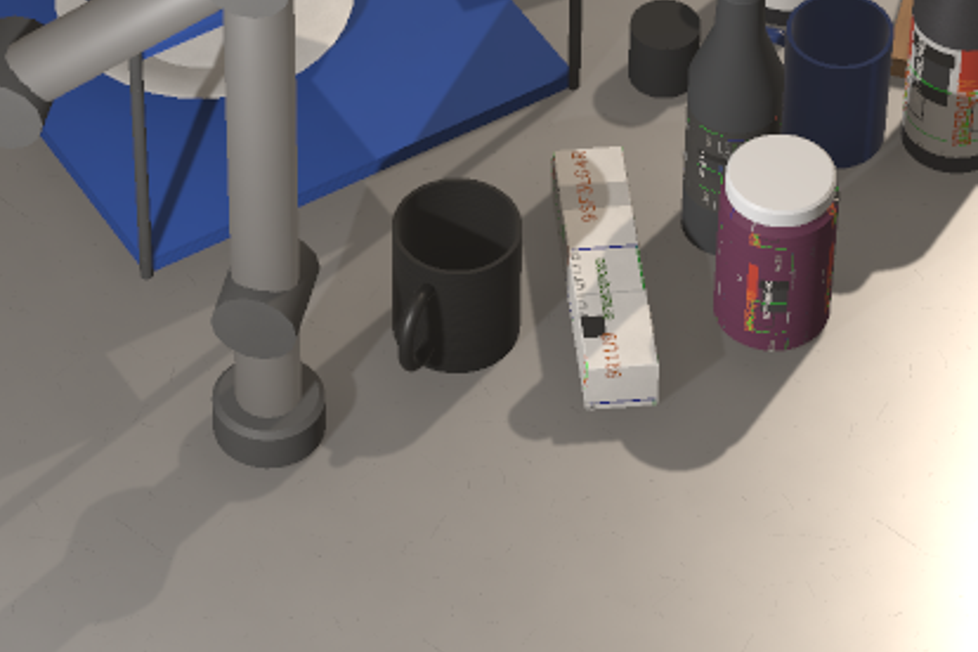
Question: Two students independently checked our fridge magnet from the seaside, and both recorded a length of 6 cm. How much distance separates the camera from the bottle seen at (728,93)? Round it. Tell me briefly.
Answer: It's about 358 cm away.

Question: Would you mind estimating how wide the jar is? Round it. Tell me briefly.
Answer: 7 cm or so.

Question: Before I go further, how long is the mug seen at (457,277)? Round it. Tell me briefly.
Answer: around 12 cm

